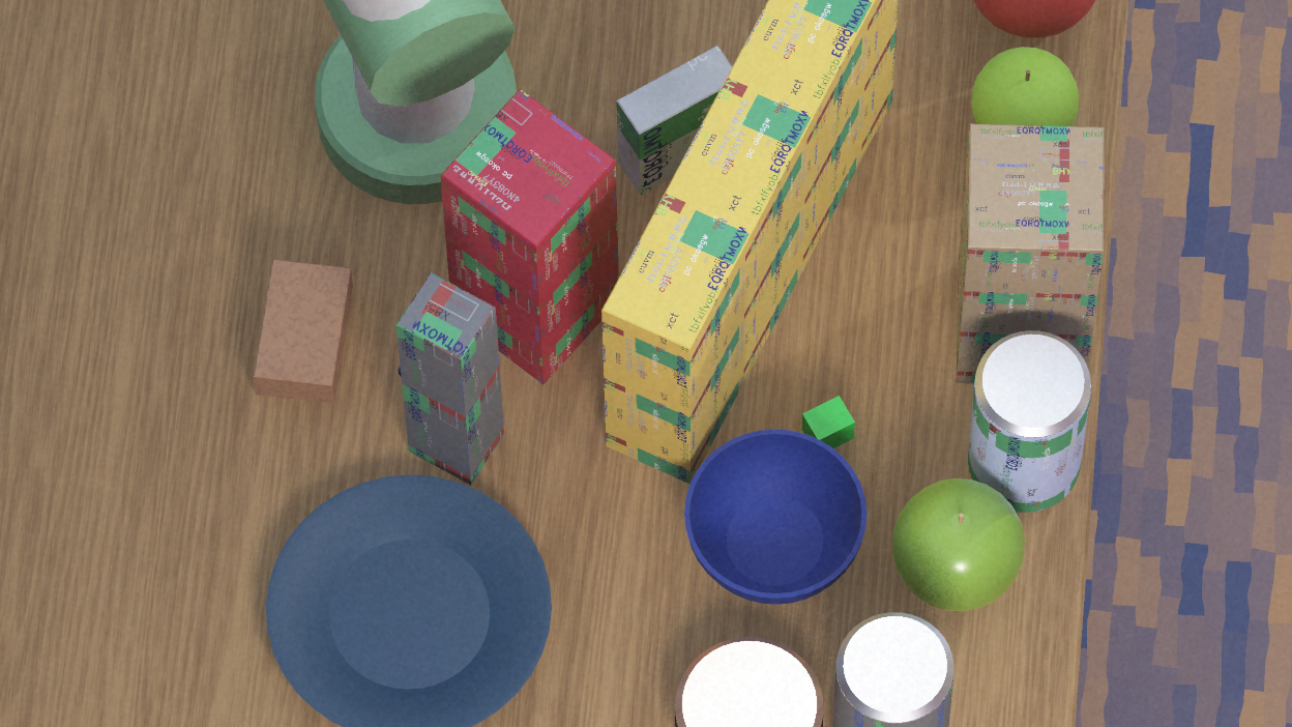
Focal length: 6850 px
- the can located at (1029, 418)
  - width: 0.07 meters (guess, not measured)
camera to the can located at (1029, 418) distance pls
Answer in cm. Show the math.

Real size ≈ 6.5 cm
Opposite edges: (972, 414), (1085, 428)
Apparent size = √((1085 - 972)² + (428 - 414)²) = 114 px
Distance from the camera = focal length · real size / apparent size = 6850 · 6.5 / 114 = 390.6 cm
